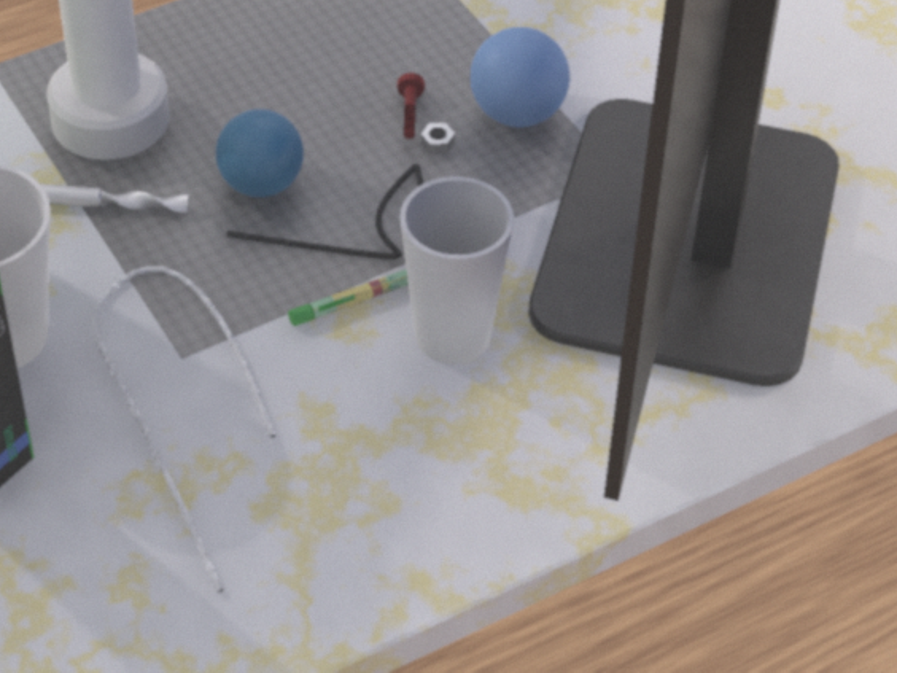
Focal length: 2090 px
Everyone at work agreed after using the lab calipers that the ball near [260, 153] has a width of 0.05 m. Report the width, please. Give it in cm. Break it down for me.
True size ≈ 5.0 cm (your figure)
Answer: 5.0 cm
